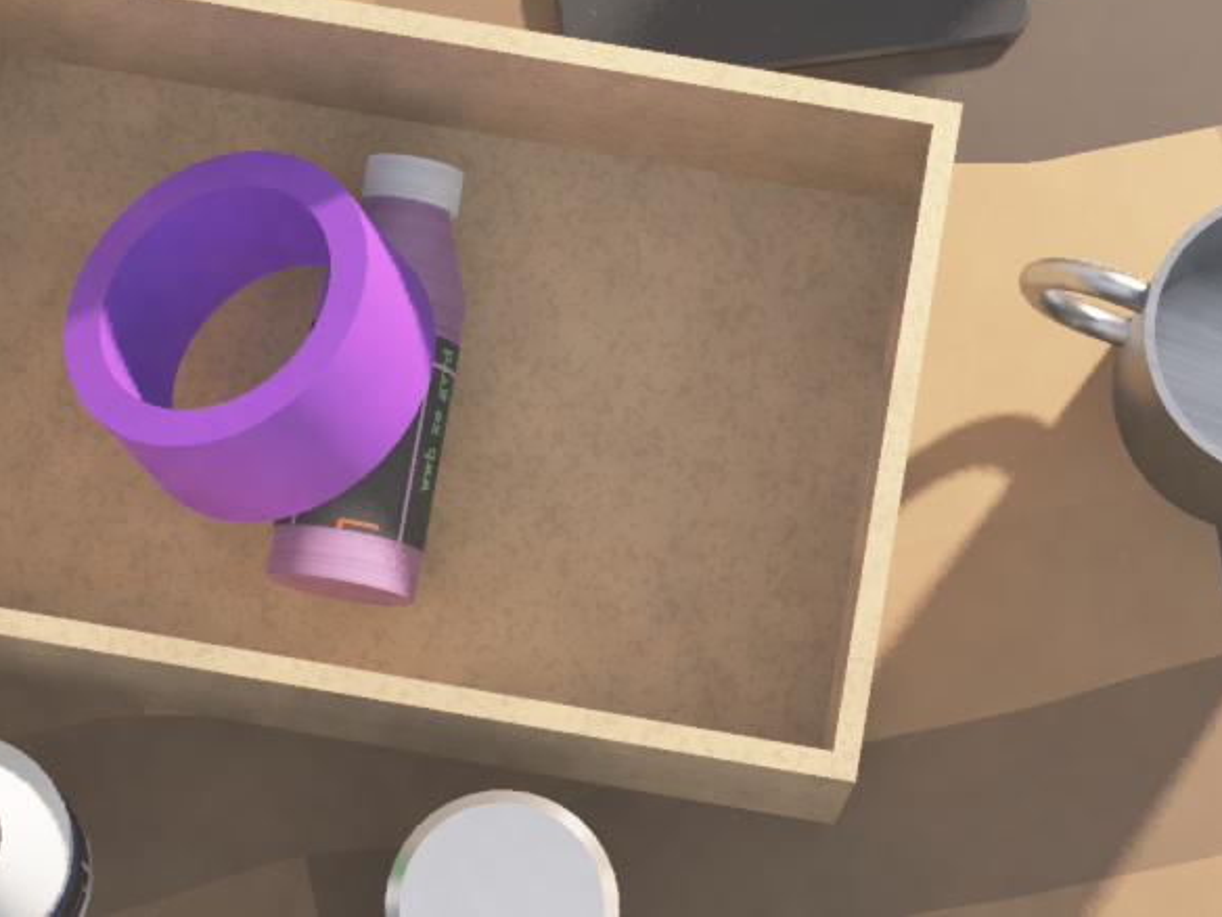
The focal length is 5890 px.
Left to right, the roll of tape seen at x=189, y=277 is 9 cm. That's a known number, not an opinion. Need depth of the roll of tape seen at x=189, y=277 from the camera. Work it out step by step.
Real size: about 9.0 cm (as stated)
Endpoints: (125, 448), (376, 226)
Size in the image = sqrt((376 - 125)^2 + (448 - 226)^2) = 335 px
Depth = focal length * real size / size in the image = 5890 * 9.0 / 335 = 158.2 cm
